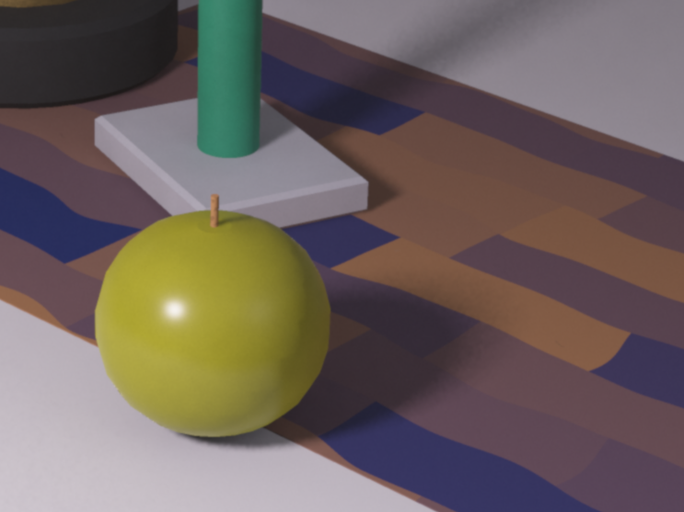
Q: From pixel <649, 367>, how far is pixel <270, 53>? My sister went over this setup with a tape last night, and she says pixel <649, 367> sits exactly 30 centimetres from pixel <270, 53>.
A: 30 centimetres
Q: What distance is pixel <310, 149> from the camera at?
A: 93.2 centimetres
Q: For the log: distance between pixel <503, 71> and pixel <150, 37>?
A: 15.5 centimetres
